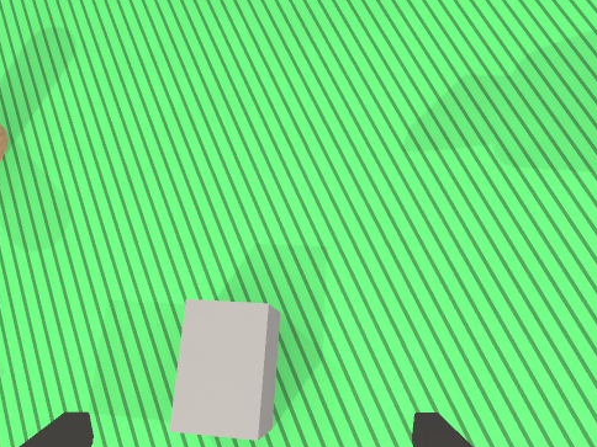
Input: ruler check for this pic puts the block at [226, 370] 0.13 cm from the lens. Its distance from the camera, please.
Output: About 21.3 cm, going by the photo. Is 0.13 cm a typo?
